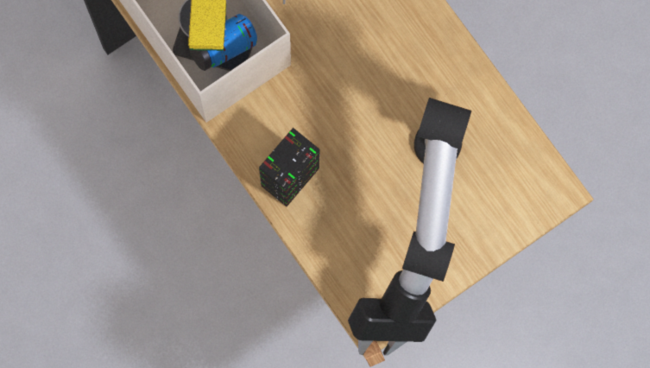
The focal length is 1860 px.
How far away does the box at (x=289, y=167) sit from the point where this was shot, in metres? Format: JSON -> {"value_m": 3.4}
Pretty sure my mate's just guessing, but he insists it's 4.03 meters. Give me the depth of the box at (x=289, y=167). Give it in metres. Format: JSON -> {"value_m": 3.4}
